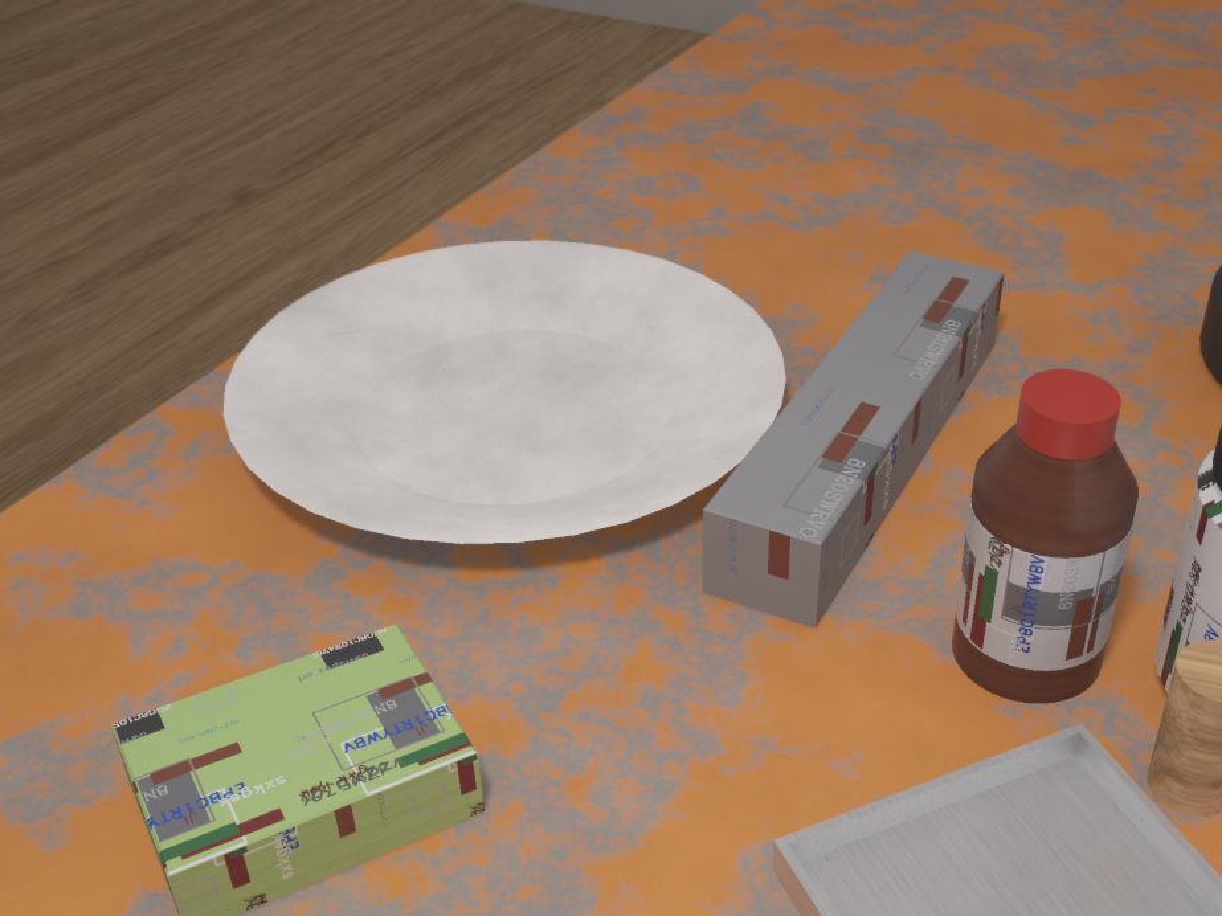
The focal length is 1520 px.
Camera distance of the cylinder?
It's about 0.442 meters away.
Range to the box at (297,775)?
Maybe 0.432 meters.
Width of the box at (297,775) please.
I'd say 0.088 meters.
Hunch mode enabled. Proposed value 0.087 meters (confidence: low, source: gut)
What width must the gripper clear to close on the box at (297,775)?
Somewhere near 0.088 meters.
